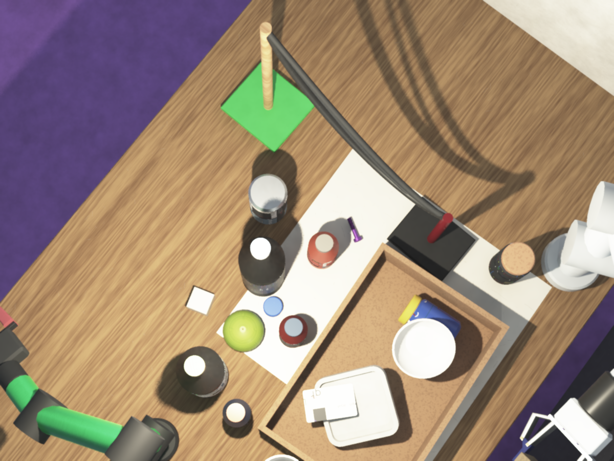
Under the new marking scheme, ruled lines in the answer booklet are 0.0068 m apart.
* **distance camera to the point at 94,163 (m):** 2.96
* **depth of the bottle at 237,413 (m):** 1.81
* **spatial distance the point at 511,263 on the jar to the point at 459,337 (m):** 0.18
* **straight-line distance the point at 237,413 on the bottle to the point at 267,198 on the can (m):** 0.36
